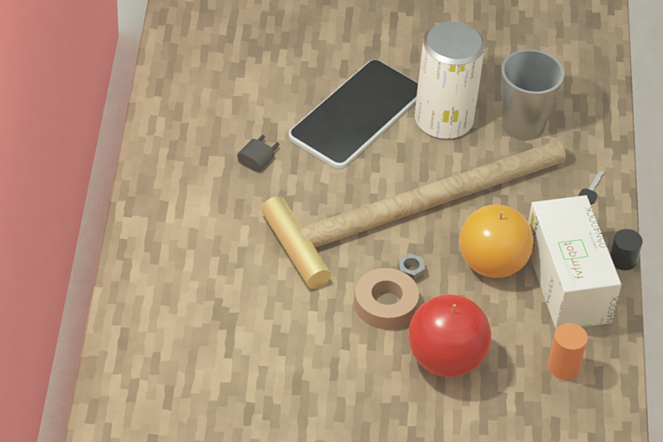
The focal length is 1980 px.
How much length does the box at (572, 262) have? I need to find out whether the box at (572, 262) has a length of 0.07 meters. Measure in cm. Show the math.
Depth ≈ 203.3 cm
Opposite edges: (550, 200), (594, 324)
Apparent size = sqrt((594 - 550)^2 + (324 - 200)^2) = 132 px
Physical size = depth * apparent size / focal length = 203.3 * 132 / 1980 = 13.6 cm
